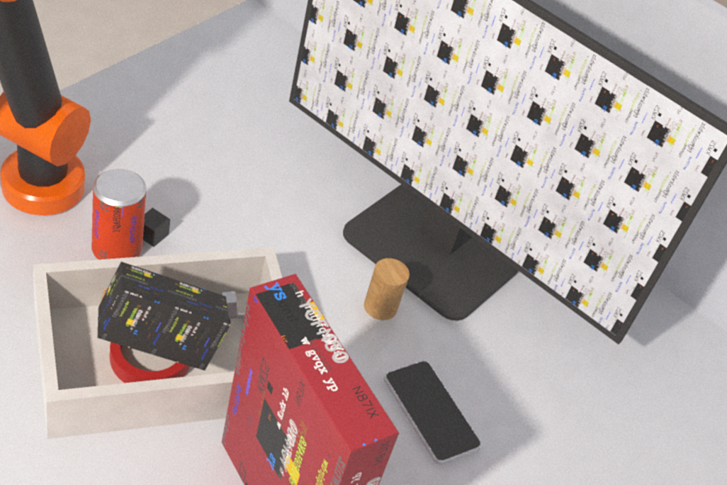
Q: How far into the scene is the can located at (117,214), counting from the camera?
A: It's about 1.39m away.
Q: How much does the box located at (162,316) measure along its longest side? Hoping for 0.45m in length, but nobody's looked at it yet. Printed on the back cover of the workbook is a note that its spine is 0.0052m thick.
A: Somewhere around 0.14m.
